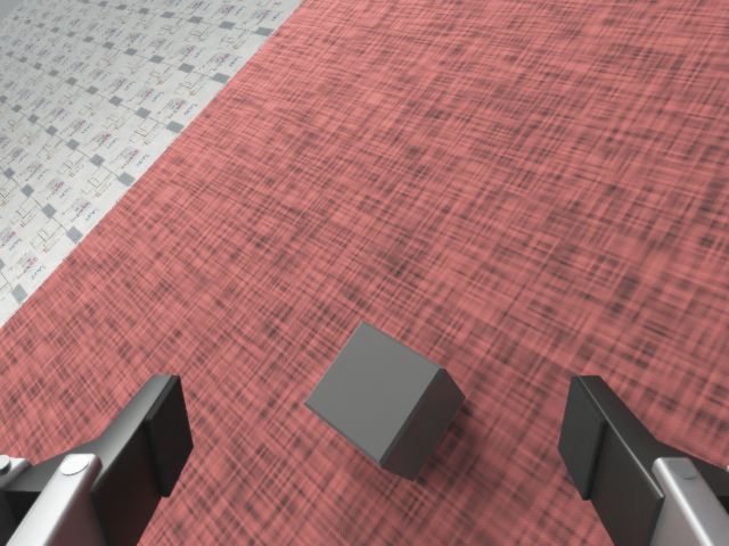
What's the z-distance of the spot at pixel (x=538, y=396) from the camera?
18.5 centimetres, roughly.
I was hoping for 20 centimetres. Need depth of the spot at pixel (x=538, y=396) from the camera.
Close to 18.5 centimetres.
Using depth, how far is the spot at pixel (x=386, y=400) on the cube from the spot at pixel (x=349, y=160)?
17.1 centimetres
